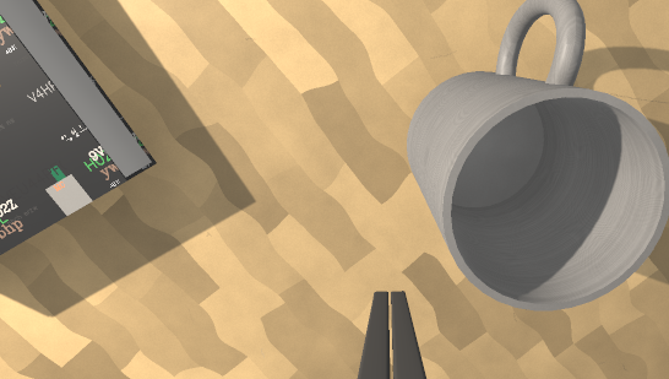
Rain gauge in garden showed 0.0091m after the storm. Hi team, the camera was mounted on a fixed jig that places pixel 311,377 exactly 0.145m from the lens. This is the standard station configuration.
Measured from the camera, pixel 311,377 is 0.145m away.
